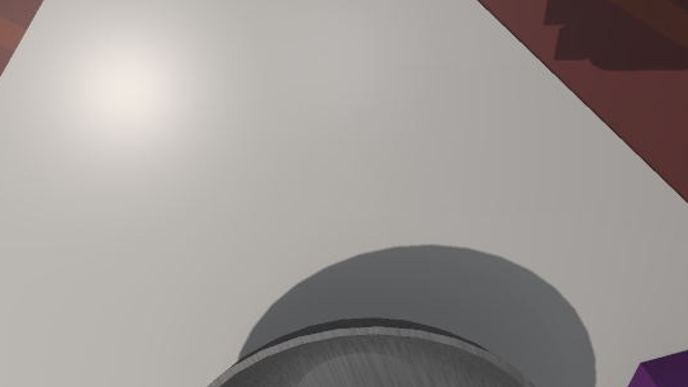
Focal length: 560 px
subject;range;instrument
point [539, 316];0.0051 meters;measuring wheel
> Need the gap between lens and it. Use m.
That 0.0051 meters doesn't fit this picture. I'd estimate 0.235 meters.
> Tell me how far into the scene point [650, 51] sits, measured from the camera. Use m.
0.192 meters
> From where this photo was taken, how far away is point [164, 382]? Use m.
0.246 meters
